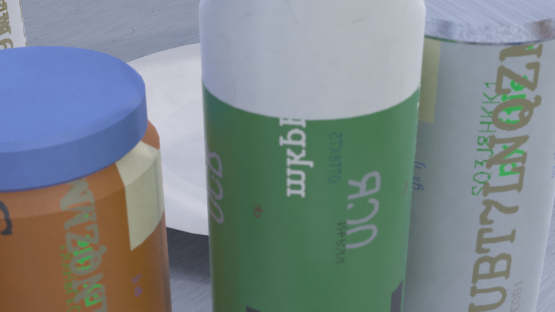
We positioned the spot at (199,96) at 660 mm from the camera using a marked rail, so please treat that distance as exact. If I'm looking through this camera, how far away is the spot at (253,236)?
321 mm
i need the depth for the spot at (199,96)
660 mm
